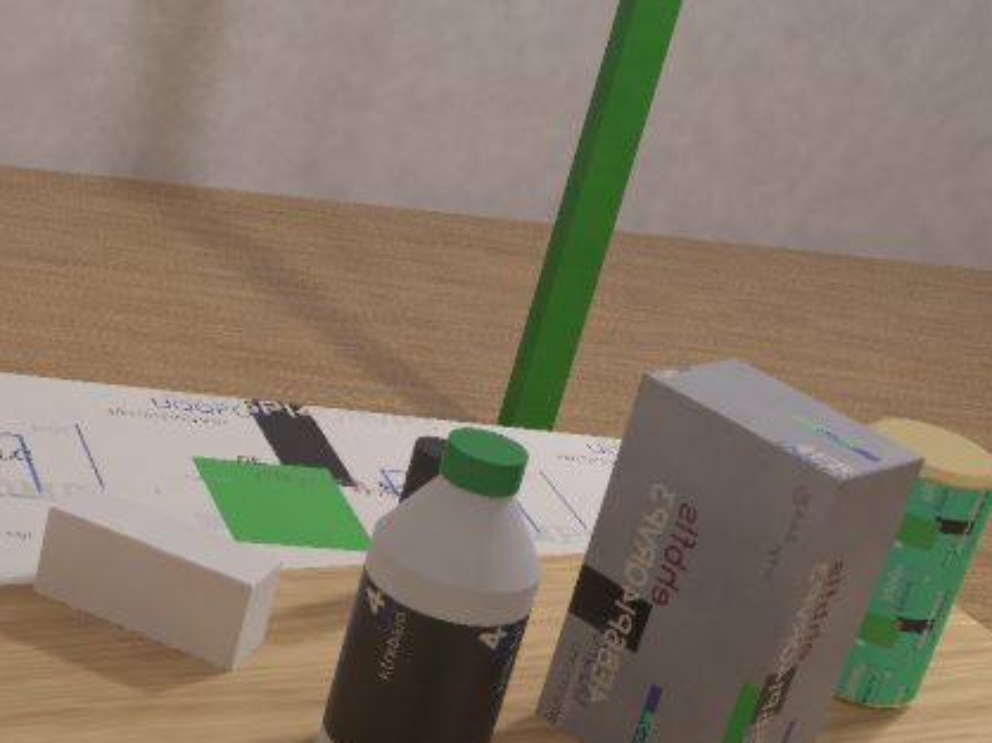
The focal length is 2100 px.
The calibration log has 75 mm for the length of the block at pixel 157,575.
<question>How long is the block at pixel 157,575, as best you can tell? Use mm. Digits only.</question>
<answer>75</answer>
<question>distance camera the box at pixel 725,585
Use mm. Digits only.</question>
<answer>637</answer>
